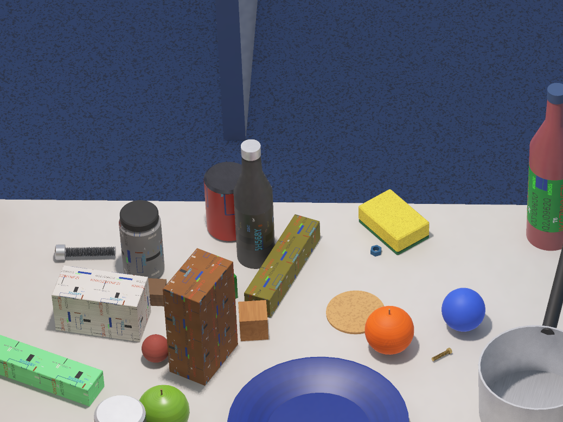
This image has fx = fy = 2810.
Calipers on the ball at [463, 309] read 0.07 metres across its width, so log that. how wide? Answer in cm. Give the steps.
Actual span ≈ 7.0 cm (given)
Answer: 7.0 cm
